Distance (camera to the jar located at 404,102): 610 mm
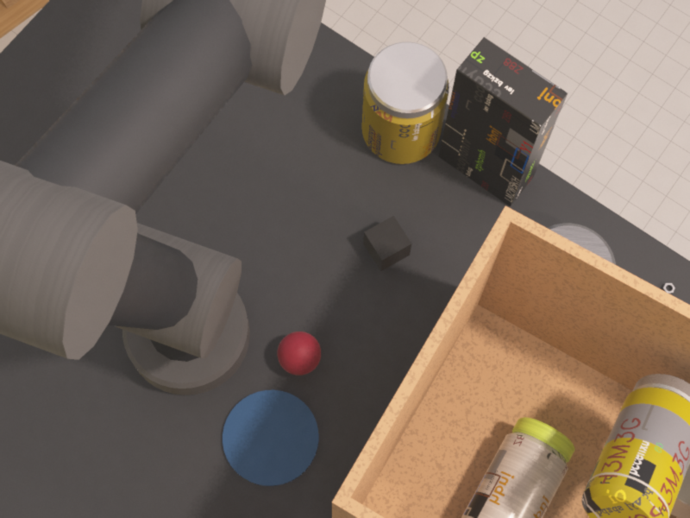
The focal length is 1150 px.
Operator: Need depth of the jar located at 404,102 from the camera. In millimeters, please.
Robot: 610 mm.
